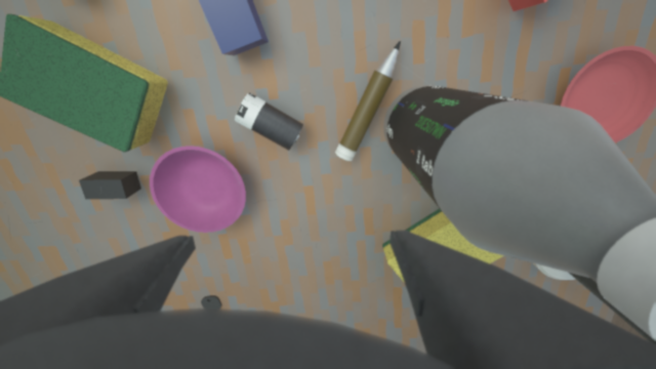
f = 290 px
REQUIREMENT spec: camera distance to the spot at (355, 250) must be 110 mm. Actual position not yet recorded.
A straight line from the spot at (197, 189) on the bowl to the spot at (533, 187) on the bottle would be 260 mm long.
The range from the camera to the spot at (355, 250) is 303 mm.
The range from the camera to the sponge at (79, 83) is 205 mm.
